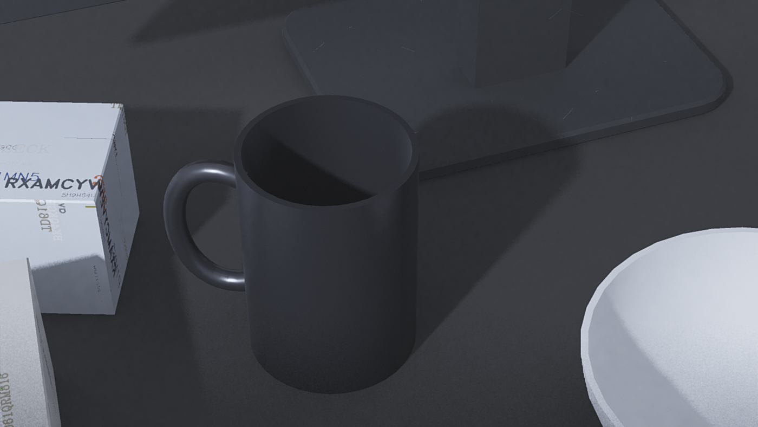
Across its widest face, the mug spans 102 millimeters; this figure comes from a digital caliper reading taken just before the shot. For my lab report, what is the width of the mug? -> 102 millimeters
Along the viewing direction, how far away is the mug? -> ~531 millimeters
